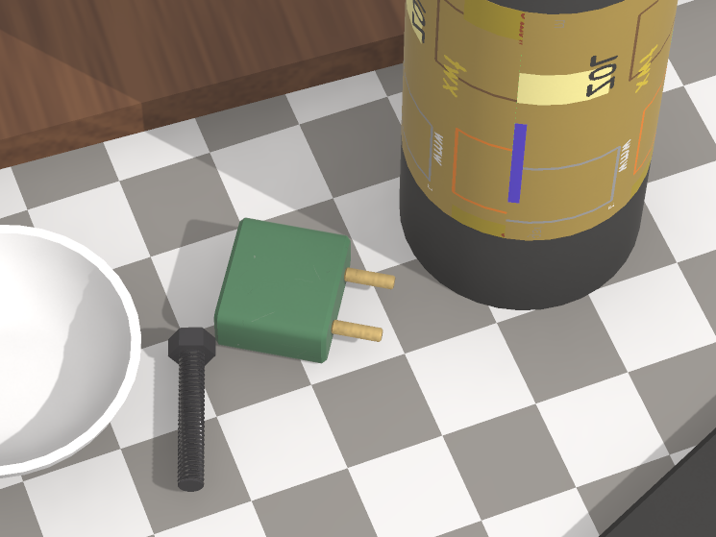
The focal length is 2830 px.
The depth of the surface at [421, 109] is 811 mm.
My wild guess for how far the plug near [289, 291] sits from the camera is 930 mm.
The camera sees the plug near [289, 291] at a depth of 850 mm.
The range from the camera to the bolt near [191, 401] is 840 mm.
